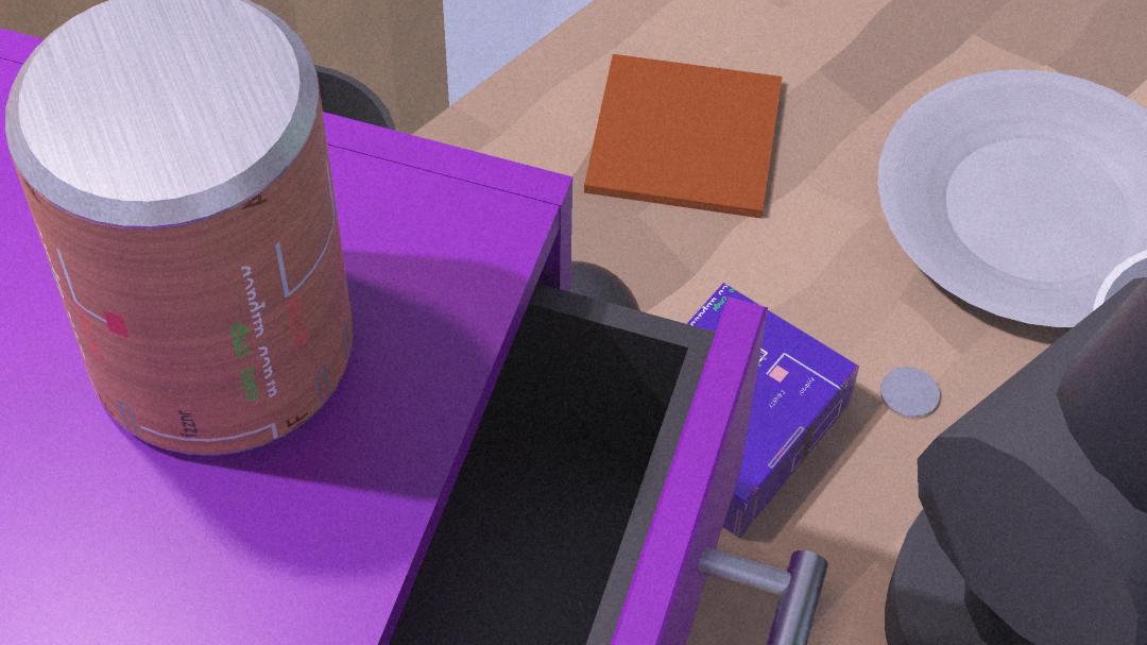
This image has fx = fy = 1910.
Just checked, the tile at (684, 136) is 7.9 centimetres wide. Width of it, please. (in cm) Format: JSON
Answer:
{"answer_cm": 7.9}
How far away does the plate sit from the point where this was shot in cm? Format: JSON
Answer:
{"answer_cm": 84}
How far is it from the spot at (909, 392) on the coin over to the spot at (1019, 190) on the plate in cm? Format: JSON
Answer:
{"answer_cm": 11.9}
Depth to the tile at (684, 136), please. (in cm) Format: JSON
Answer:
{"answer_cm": 86.3}
